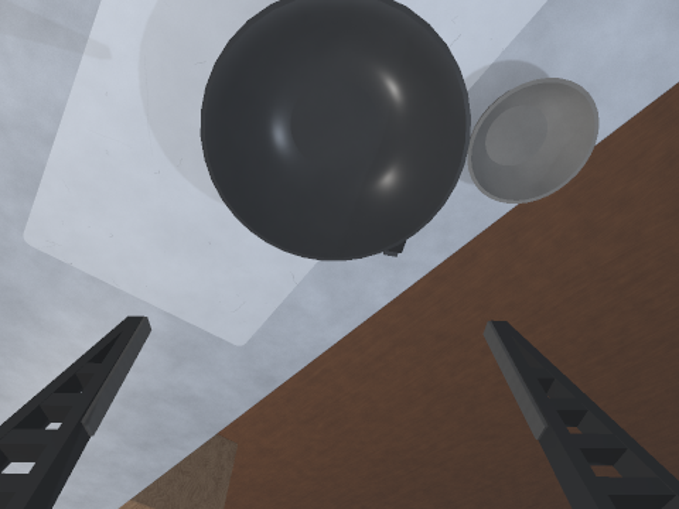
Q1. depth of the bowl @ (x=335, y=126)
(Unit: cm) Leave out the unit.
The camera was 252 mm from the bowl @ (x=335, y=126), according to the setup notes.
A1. 25.2

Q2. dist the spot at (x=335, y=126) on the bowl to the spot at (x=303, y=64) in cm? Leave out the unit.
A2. 4.4

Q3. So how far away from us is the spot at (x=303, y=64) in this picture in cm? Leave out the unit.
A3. 22.7

